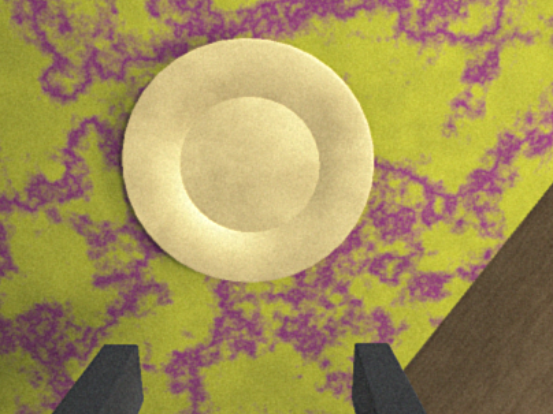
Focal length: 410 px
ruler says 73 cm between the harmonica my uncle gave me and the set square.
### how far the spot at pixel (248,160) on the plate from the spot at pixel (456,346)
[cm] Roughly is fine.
59 cm.

